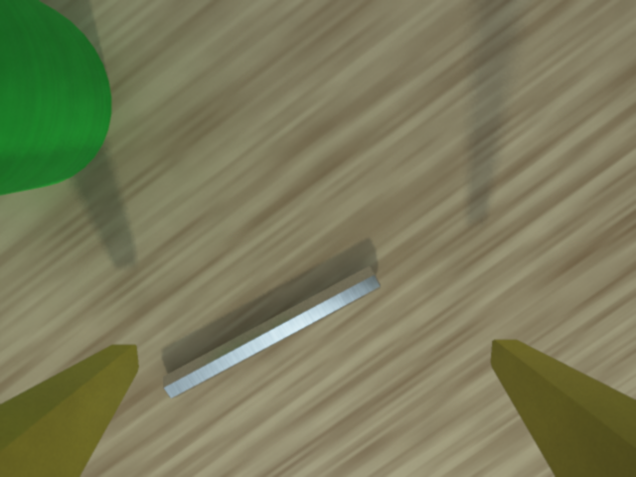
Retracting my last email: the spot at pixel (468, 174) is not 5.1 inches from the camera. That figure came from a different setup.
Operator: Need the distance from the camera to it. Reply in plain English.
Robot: The range from the camera to the spot at pixel (468, 174) is 5.9 inches.
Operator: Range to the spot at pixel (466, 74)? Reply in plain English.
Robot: The camera sees the spot at pixel (466, 74) at a depth of 5.7 inches.
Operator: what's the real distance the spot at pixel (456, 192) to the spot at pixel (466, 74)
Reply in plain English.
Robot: Measured in 3D, the distance from the spot at pixel (456, 192) to the spot at pixel (466, 74) is 1.5 inches.
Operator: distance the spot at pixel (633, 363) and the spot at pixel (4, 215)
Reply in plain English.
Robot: Taking depth into account, the spot at pixel (633, 363) and the spot at pixel (4, 215) are 8.9 inches apart.
